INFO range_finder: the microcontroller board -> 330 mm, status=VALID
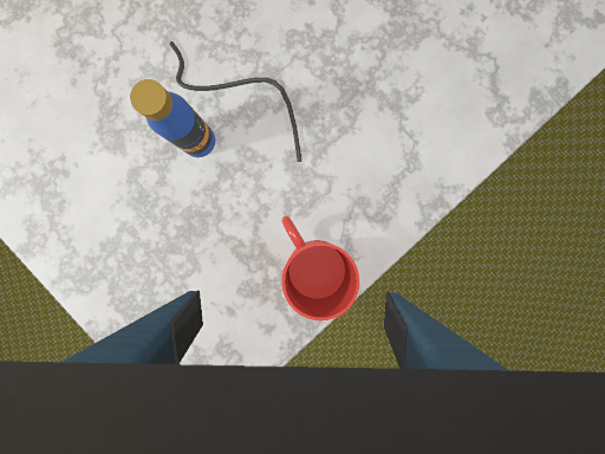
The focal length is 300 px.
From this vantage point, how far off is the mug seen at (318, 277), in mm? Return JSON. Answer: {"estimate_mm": 362}
